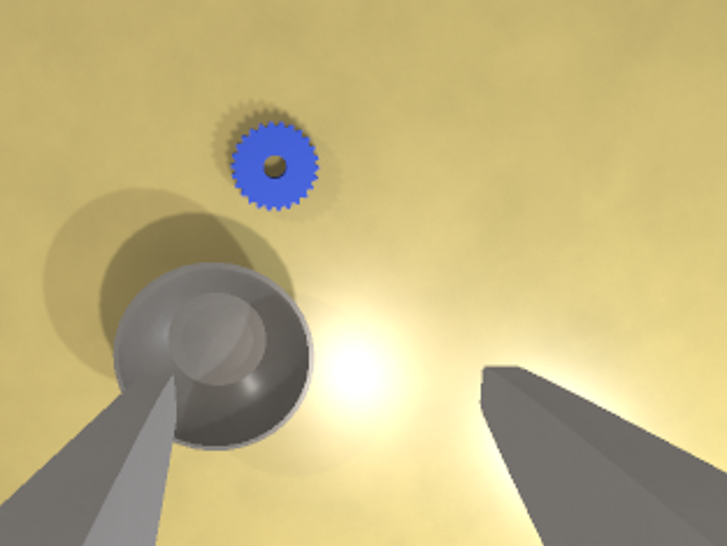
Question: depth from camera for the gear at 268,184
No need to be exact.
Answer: 38 centimetres

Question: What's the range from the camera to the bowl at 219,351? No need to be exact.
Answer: 41 centimetres

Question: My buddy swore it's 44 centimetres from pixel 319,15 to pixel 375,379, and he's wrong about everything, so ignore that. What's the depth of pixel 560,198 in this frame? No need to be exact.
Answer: 43 centimetres

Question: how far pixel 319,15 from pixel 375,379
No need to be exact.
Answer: 23 centimetres

